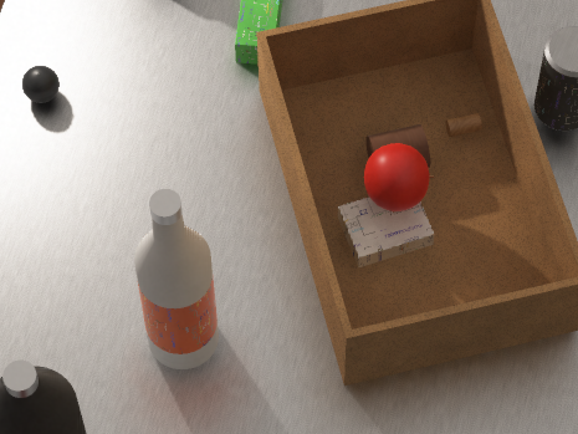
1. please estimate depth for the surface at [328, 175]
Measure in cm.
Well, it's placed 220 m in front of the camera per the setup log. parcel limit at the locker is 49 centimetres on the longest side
It looks closer to 220 centimetres, so I'd double-check that 220 m.
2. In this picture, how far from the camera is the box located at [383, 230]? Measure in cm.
214 centimetres.
